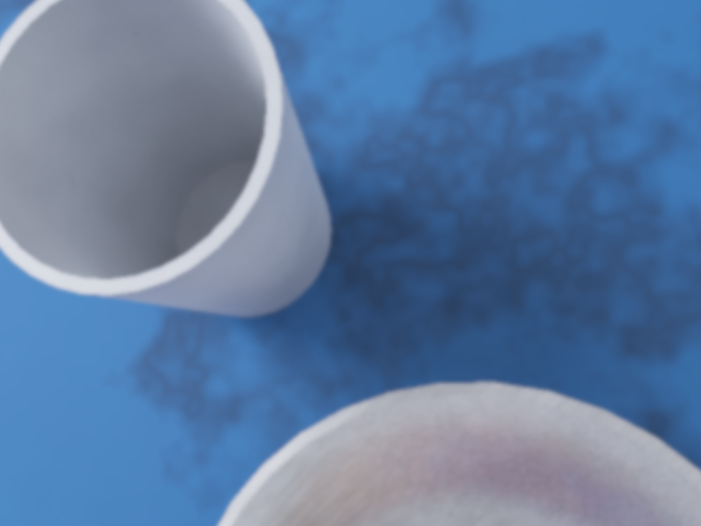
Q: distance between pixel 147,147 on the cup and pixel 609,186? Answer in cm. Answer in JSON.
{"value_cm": 13}
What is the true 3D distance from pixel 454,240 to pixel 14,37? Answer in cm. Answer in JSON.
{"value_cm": 13.6}
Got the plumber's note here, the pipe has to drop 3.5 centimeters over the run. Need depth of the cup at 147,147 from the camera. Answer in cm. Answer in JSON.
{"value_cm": 27}
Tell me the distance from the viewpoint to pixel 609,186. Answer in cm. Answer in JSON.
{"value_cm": 27.9}
